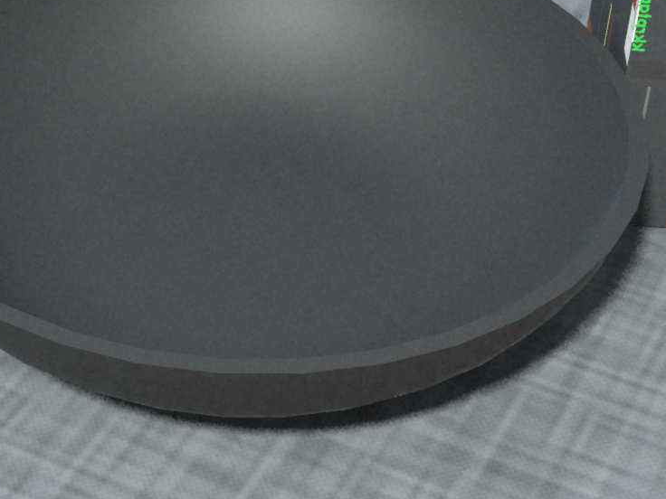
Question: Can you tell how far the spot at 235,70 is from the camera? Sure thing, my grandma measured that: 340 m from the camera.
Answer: About 344 mm, going by the photo. Is 340 m a typo?

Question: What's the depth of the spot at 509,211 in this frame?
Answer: 314 mm

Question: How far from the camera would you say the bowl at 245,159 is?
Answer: 332 mm

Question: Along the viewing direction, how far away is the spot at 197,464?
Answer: 277 mm

